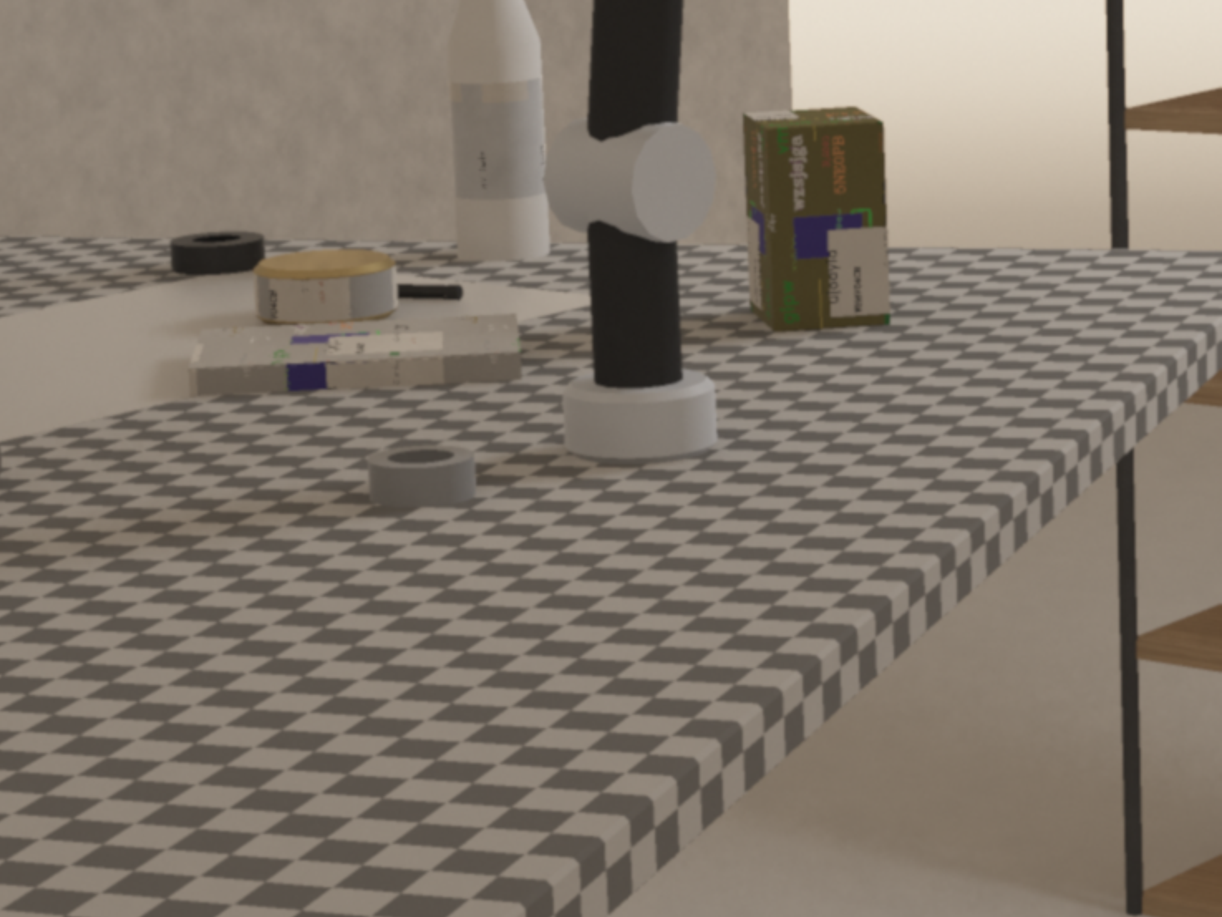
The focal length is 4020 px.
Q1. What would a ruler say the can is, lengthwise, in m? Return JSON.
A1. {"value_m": 0.08}

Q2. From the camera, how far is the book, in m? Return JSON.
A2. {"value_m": 2.19}

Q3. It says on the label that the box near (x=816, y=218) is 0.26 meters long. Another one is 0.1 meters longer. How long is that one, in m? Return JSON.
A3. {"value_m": 0.36}

